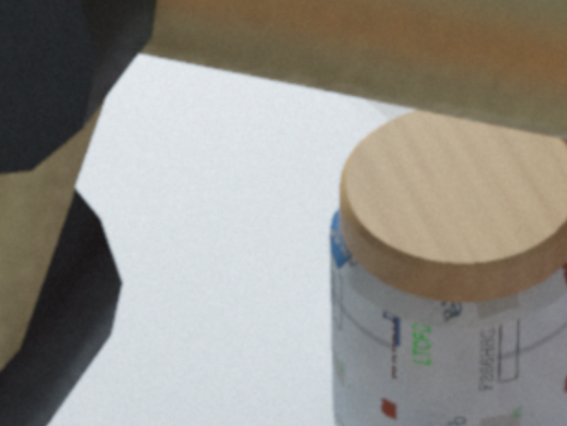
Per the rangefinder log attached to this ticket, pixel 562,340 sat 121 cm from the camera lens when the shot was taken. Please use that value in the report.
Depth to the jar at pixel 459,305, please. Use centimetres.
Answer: 119
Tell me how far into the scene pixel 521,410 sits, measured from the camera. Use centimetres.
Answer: 122
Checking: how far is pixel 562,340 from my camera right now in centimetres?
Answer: 121
